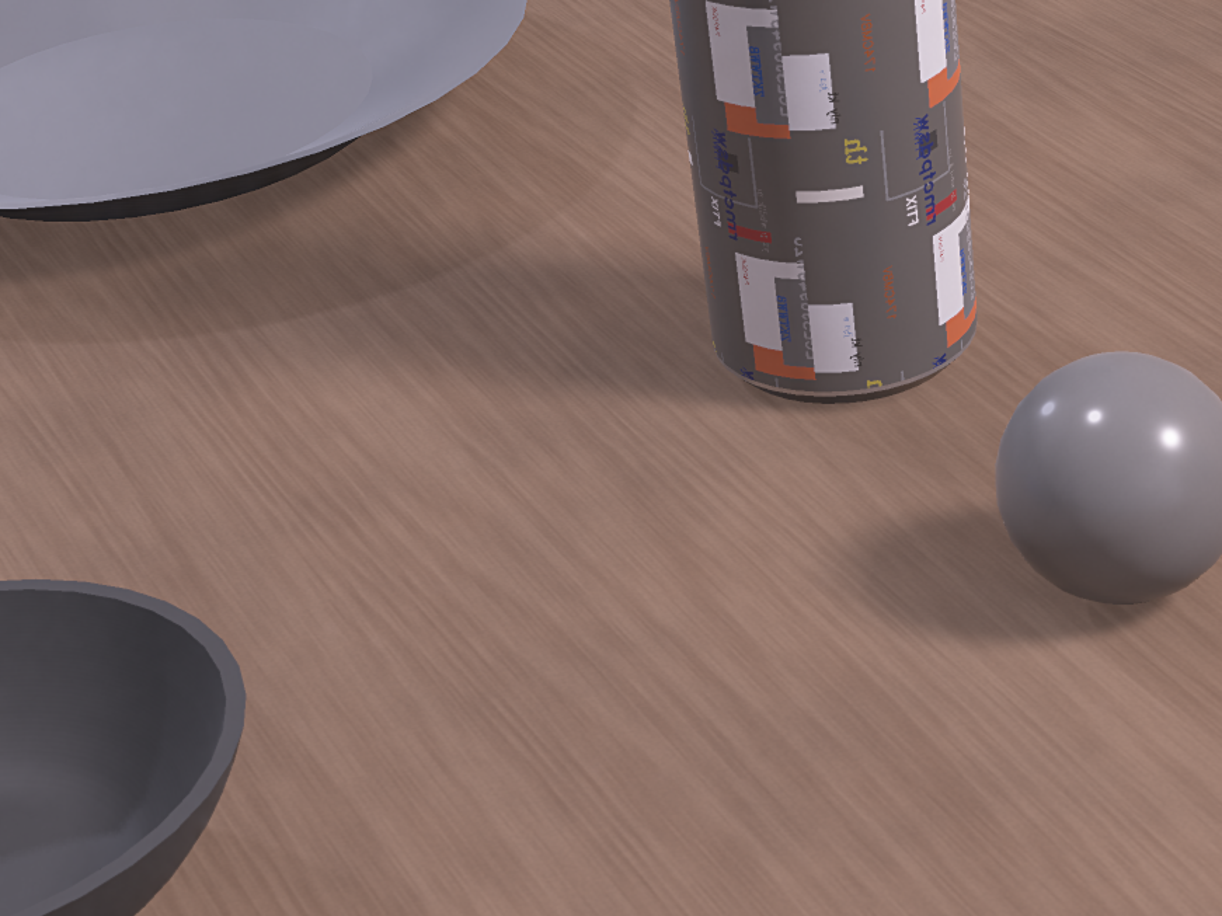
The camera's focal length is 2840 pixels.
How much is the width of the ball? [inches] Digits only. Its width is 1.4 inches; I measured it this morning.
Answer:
1.4
